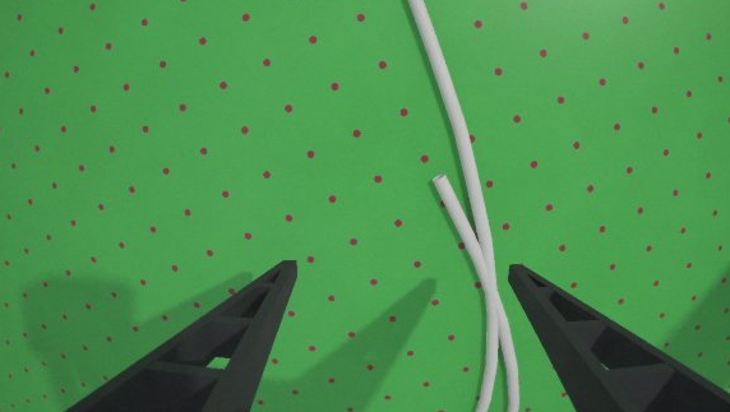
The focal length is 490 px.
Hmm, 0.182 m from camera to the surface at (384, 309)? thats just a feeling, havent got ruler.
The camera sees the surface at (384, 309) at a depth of 0.222 m.
